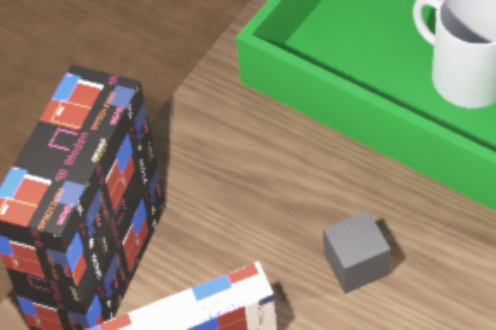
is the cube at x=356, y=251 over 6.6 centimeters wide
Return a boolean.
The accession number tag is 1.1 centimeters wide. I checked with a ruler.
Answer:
false
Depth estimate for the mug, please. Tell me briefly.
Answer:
The depth is 125.9 centimeters.
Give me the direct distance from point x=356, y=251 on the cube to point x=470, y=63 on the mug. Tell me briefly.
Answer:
I get 23 centimeters.
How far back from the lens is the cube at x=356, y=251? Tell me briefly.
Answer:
It's 114.8 centimeters away.
